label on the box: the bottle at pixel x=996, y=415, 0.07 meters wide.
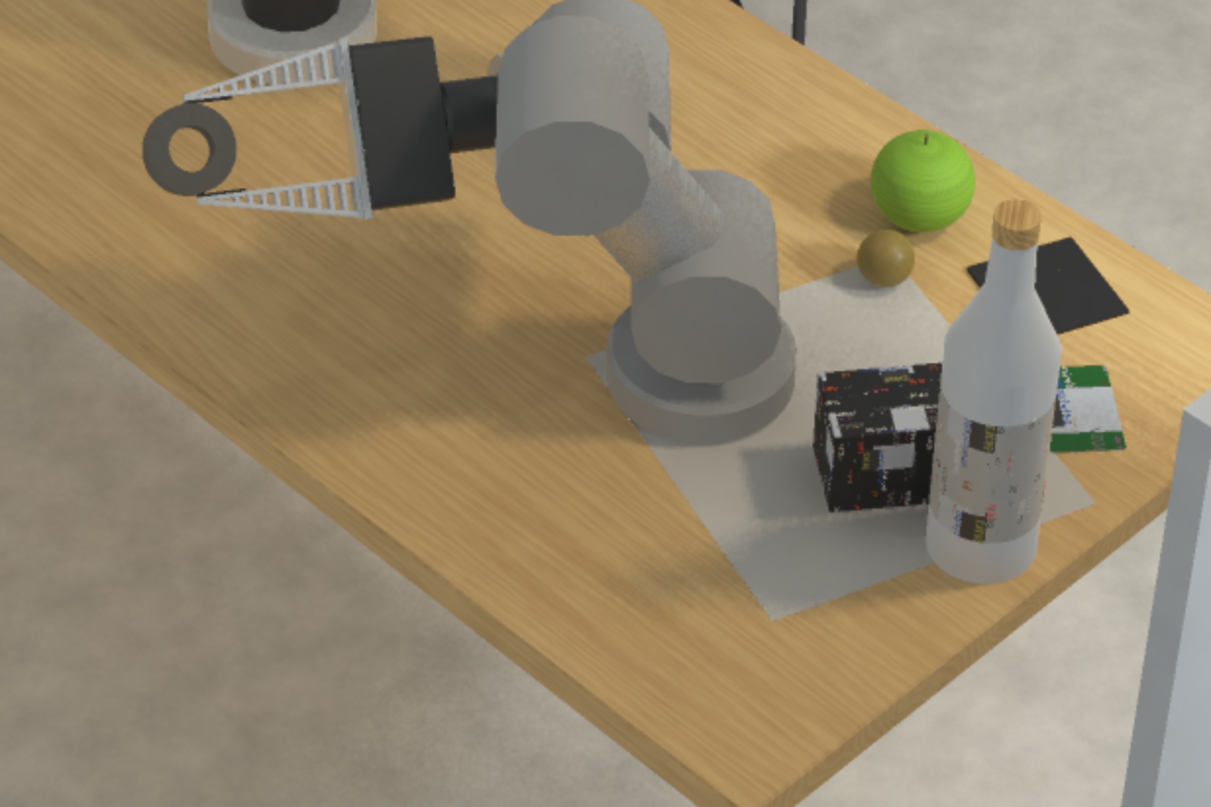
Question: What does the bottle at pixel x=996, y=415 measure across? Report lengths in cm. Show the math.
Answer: Physical size = 7.0 cm (from the question)
No estimate is needed, so the answer is 7.0 cm.
